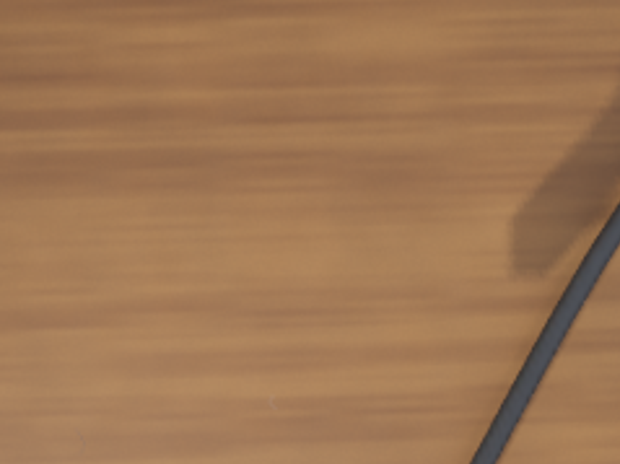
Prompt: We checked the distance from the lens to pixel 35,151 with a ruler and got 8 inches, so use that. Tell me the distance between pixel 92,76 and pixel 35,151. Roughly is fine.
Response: 1 inch.

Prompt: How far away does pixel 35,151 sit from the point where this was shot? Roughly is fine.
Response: 8 inches.

